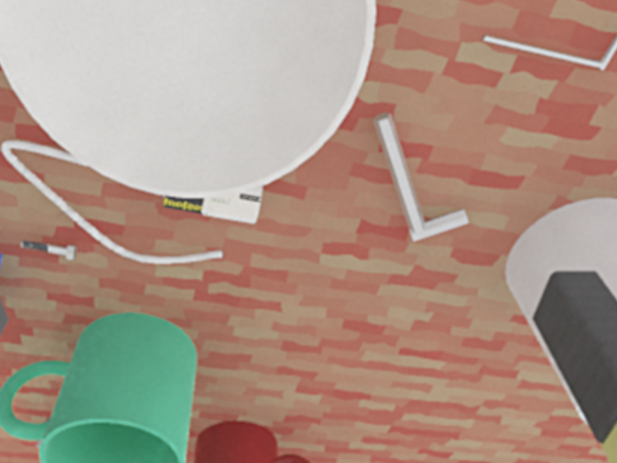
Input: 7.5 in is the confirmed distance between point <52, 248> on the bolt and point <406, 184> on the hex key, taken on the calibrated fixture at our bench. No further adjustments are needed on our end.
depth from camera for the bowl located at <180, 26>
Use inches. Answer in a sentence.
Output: That's 9 in.
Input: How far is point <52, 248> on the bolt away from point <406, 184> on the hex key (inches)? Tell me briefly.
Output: 7.5 in
